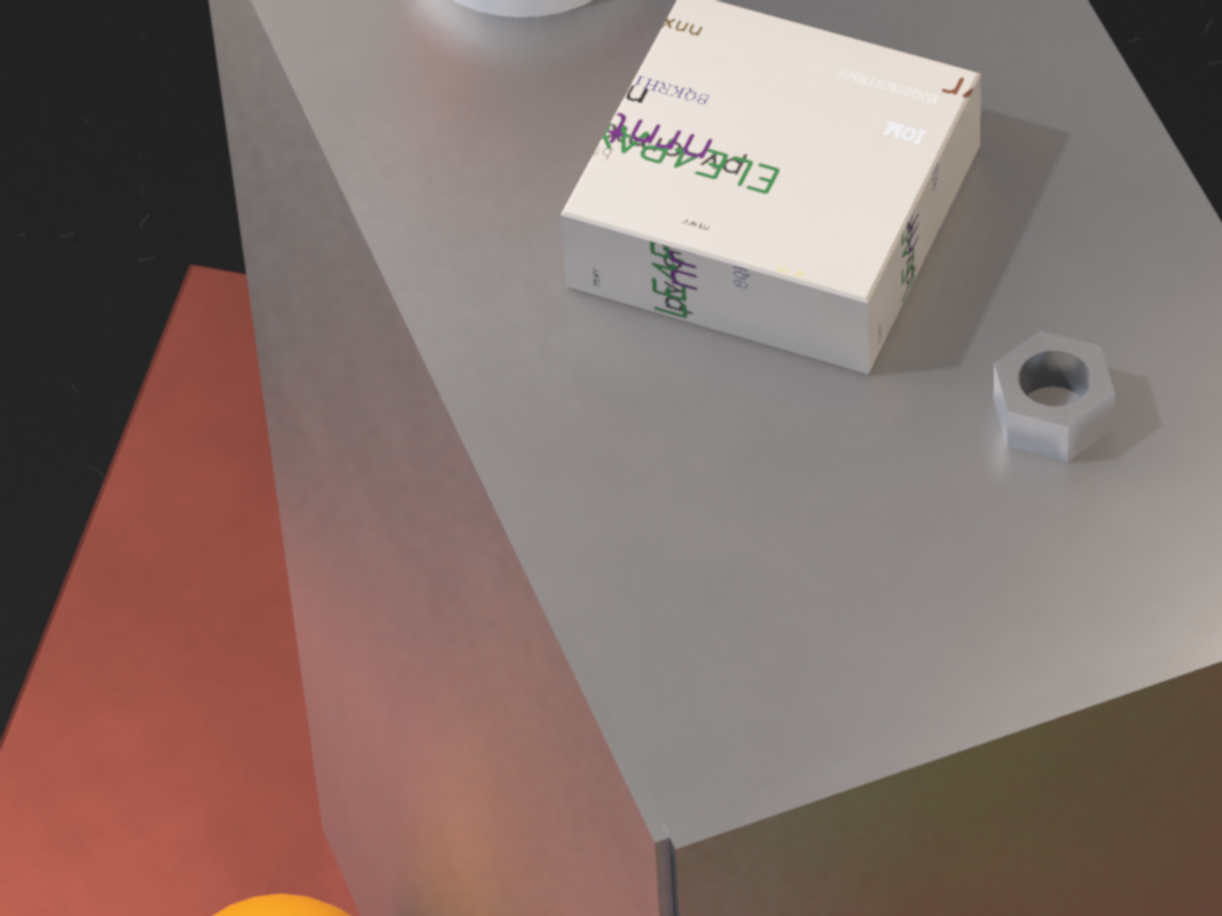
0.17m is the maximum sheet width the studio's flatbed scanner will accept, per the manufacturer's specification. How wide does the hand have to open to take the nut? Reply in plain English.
0.03m or so.
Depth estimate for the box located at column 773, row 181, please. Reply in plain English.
Roughly 1.39m from the viewpoint.
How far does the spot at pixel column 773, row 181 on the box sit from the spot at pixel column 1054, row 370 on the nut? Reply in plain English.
I'd say 0.08m.
